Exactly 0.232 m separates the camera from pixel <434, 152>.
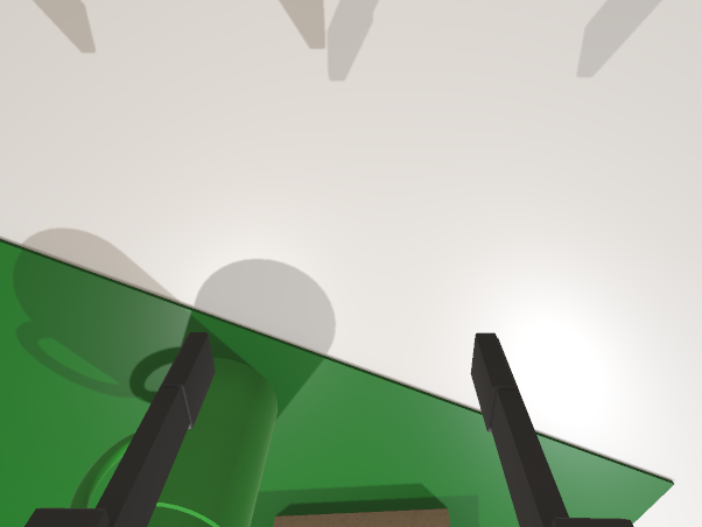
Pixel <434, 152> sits 0.232 m from the camera.
